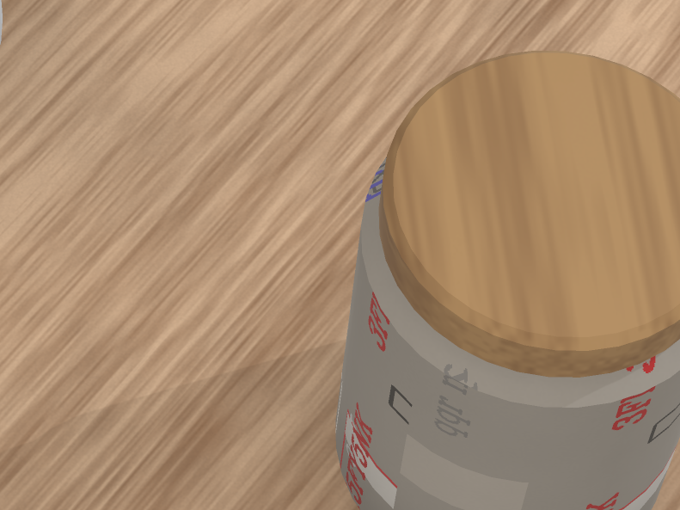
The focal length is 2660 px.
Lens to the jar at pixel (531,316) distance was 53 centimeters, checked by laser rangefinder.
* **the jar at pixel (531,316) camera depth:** 53 centimeters
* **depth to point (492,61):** 56.2 centimeters
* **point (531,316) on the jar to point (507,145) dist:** 4.1 centimeters
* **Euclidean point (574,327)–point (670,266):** 2.5 centimeters
